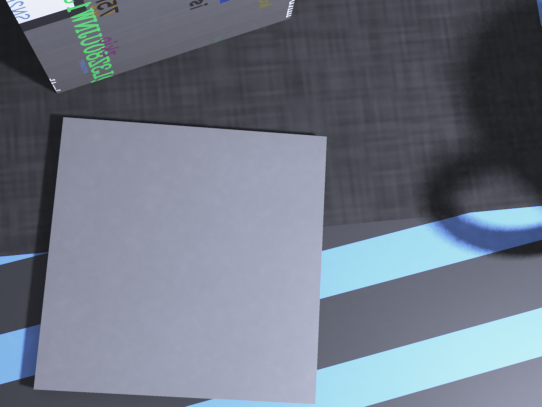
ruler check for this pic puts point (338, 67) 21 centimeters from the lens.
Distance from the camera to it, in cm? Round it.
21 centimeters
